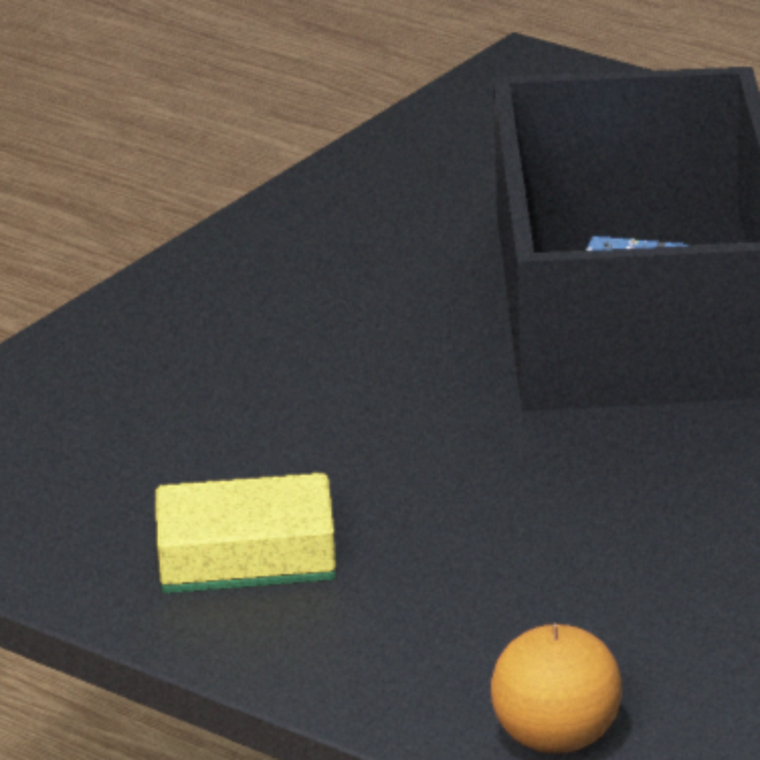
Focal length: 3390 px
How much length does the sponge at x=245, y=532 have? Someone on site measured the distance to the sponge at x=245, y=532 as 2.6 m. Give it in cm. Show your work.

Distance from the camera = 260.0 cm (from the question)
Opposite edges: (159, 540), (332, 526)
Apparent size = sqrt((332 - 159)^2 + (540 - 526)^2) = 174 px
Actual size = distance from the camera * apparent size / focal length = 260.0 * 174 / 3390 = 13.3 cm
